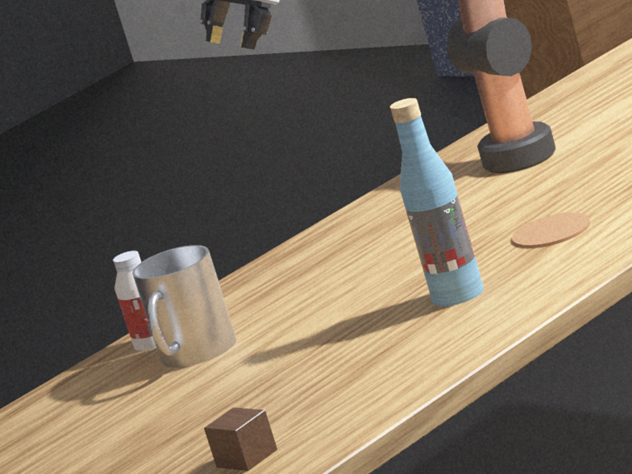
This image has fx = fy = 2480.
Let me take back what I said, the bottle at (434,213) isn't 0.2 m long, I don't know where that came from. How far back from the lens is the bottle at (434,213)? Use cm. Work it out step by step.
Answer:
Real span ≈ 23.7 cm
Opposite edges: (402, 100), (460, 303)
Span in pixels = √((460 − 402)² + (303 − 100)²) = 211 px
Distance from the camera = focal length × real span ÷ span in pixels = 2480 × 23.7 ÷ 211 = 278.6 cm
